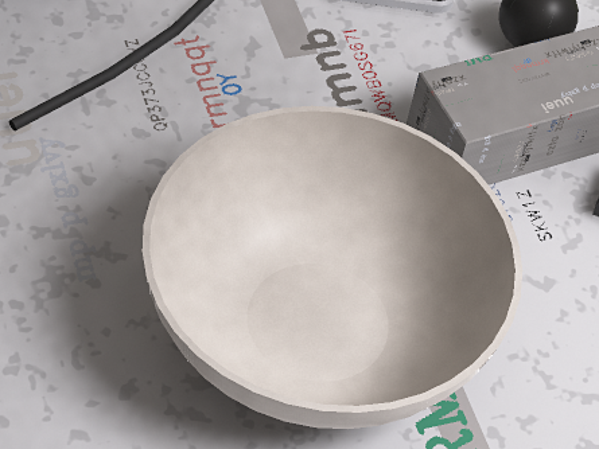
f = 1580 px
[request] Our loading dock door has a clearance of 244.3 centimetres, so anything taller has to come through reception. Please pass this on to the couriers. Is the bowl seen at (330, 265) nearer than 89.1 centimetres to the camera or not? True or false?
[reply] true
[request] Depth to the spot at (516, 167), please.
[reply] 75 centimetres
